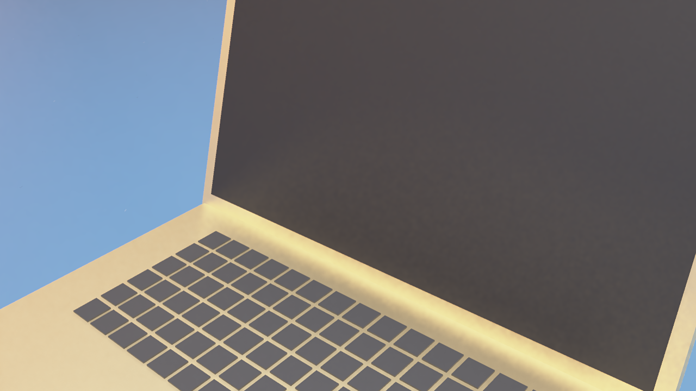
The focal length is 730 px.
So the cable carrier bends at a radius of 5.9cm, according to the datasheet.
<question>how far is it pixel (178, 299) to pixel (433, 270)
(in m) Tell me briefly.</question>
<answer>Close to 0.155 m.</answer>
